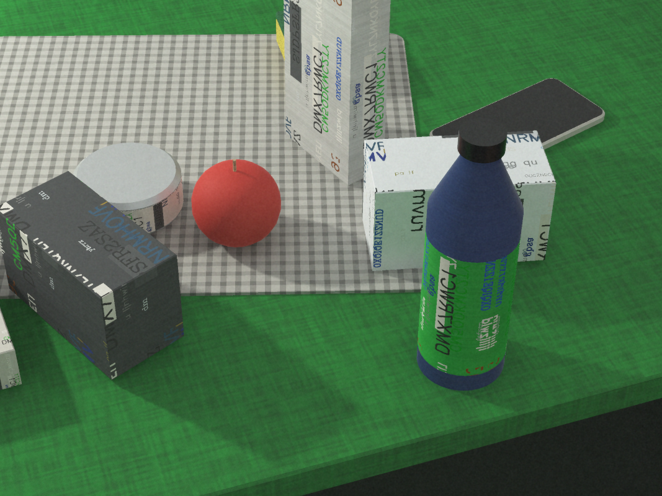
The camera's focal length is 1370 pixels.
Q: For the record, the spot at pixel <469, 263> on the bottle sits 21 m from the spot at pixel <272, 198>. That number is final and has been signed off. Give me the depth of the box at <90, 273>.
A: ~91.7 centimetres.
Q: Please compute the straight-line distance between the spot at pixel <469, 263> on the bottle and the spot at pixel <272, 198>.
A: About 21.2 centimetres, going by the photo. Is 21 m a typo?
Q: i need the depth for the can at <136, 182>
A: ~106.1 centimetres.
